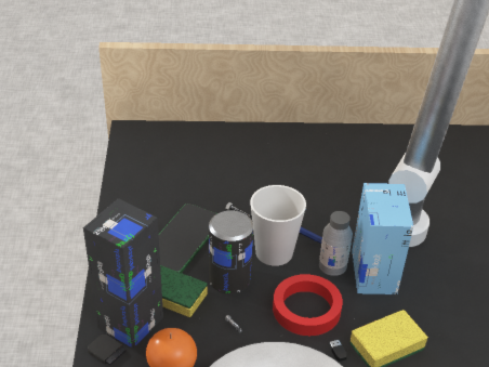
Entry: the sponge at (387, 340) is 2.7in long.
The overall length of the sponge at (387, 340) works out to 2.7in.
